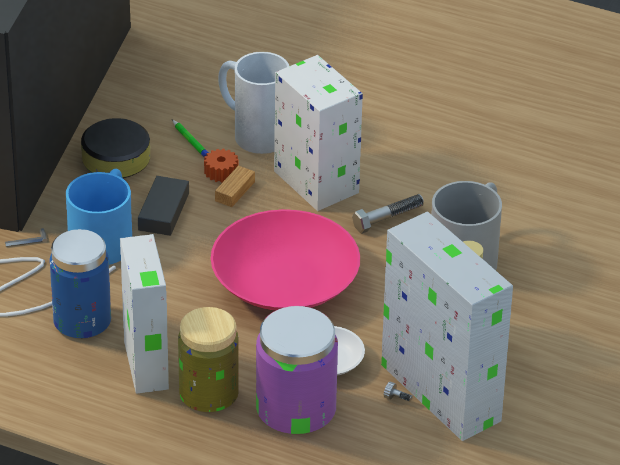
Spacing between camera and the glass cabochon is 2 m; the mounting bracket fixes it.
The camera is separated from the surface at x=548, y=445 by 3 m.
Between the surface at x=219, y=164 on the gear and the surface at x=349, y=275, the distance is 0.3 m.
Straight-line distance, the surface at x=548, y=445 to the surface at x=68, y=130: 0.8 m.
